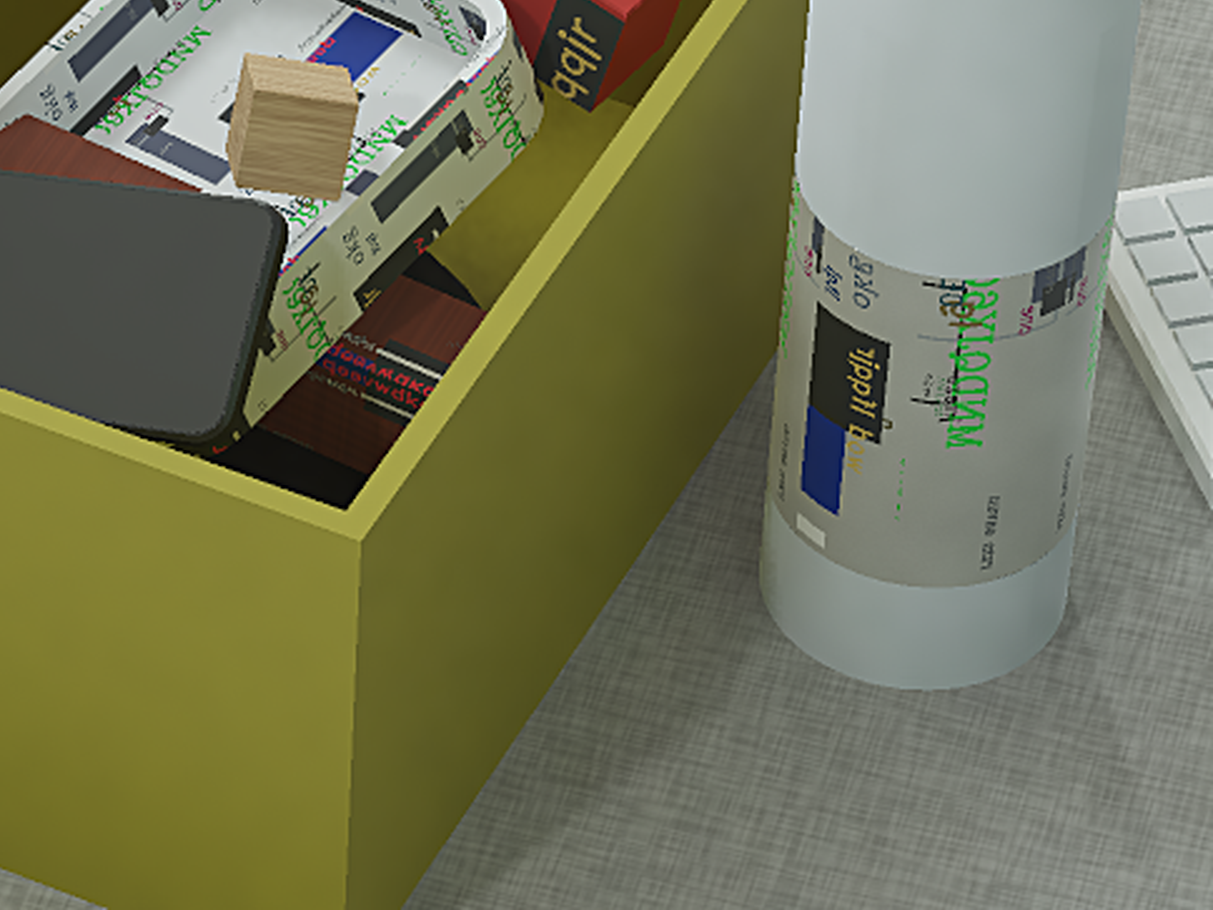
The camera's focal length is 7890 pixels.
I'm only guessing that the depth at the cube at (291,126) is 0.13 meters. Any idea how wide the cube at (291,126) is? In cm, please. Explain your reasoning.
Depth ≈ 217.9 cm
Endpoints: (232, 118), (351, 136)
Size in pixels = √((351 − 232)² + (136 − 118)²) = 120 px
True size = depth × size in pixels / focal length = 217.9 × 120 / 7890 = 3.3 cm
